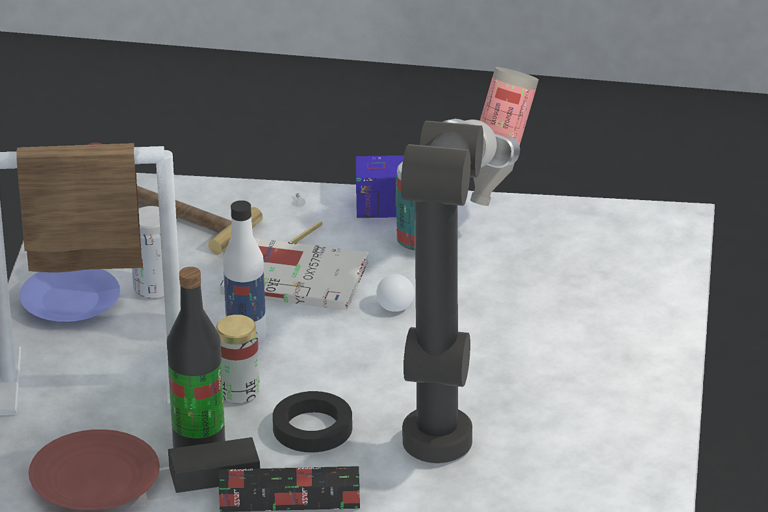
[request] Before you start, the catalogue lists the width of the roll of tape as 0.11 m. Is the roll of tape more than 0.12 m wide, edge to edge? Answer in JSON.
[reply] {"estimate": false}
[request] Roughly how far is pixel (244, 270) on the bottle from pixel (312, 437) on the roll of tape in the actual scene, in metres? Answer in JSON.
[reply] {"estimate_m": 0.29}
